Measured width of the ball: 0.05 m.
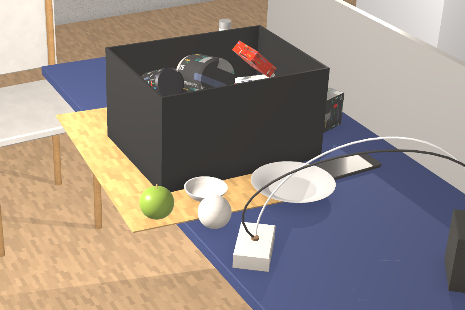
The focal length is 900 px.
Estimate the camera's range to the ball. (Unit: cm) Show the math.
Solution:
Actual size = 5.0 cm (your figure)
Edges: (202, 223), (226, 200)
Size in pixels = √((226 − 202)² + (223 − 200)²) = 33 px
Depth = focal length × actual size ÷ size in pixels = 900 × 5.0 ÷ 33 = 136.4 cm
